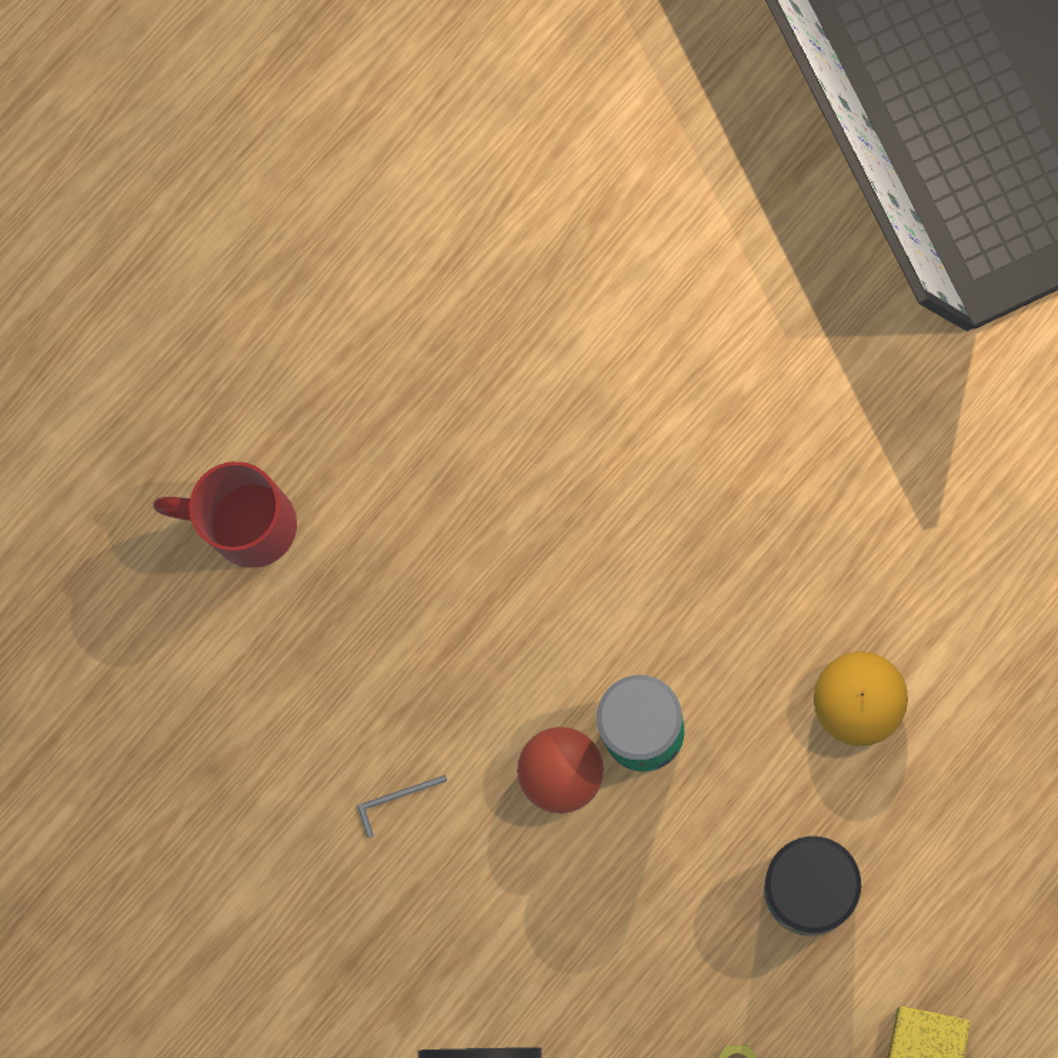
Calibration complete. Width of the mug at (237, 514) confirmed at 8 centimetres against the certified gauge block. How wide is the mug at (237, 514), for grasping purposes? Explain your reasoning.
Actual span ≈ 8.0 cm (your figure)
No estimate is needed, so the answer is 8.0 cm.
